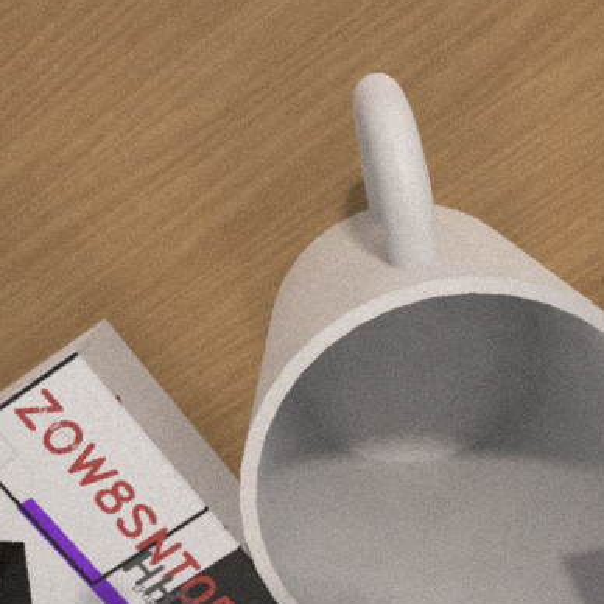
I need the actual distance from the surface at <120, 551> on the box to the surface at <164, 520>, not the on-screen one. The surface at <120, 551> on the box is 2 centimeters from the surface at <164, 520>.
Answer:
From what you told me, 2 centimeters.
